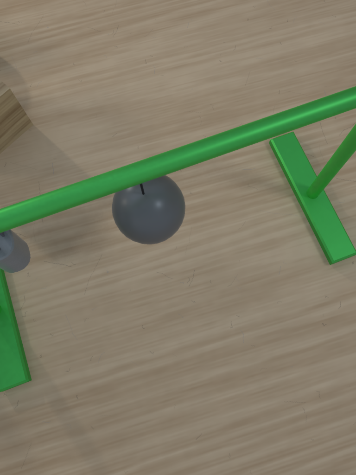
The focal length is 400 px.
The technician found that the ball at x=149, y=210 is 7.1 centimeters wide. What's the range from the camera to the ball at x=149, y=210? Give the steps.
Physical span = 7.1 cm (from the question)
Edge pixels: (116, 225), (184, 201)
Apparent span = sqrt((184 - 116)^2 + (225 - 201)^2) = 72 px
Distance = focal length * physical span / apparent span = 400 * 7.1 / 72 = 39.4 cm
